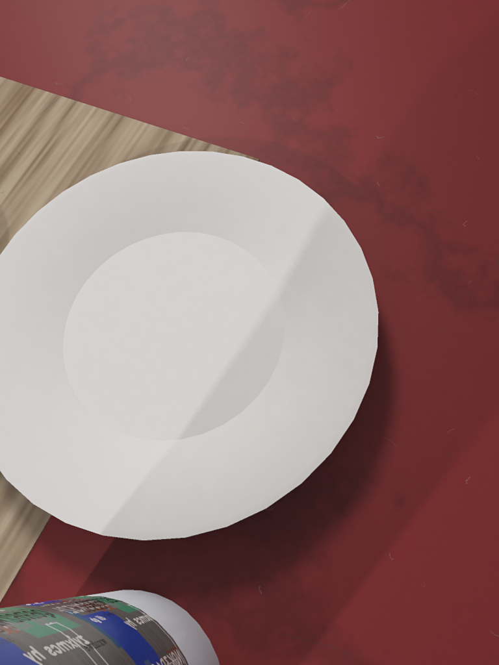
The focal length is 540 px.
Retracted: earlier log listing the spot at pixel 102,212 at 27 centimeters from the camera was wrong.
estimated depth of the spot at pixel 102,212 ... 26 centimeters.
